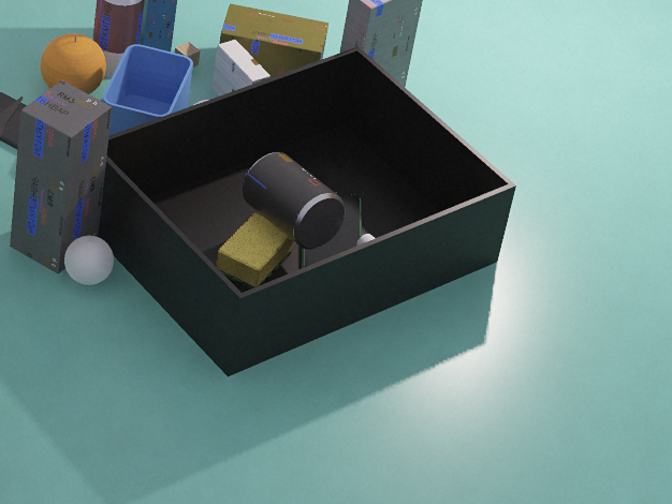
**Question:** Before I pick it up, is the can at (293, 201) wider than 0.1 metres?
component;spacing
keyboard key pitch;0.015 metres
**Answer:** No

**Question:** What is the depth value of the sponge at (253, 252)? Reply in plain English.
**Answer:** The z-distance from the camera to the sponge at (253, 252) is 2.93 metres.

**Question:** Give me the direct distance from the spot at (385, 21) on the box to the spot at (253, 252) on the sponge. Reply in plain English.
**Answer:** From the spot at (385, 21) on the box to the spot at (253, 252) on the sponge it is 0.38 metres.

